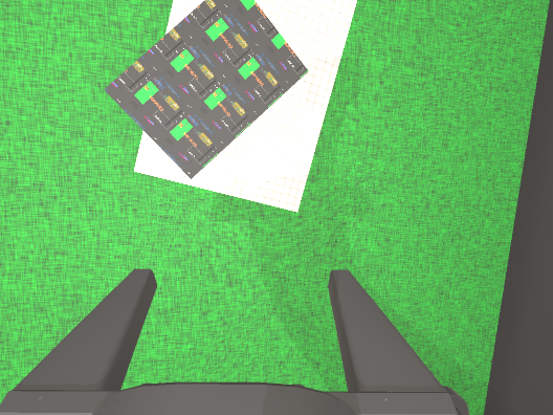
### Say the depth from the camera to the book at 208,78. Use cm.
about 34.4 cm

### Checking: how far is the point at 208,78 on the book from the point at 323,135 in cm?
about 16.1 cm

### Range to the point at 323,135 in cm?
about 40.1 cm

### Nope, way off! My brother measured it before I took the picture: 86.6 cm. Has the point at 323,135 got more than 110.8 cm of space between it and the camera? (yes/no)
no

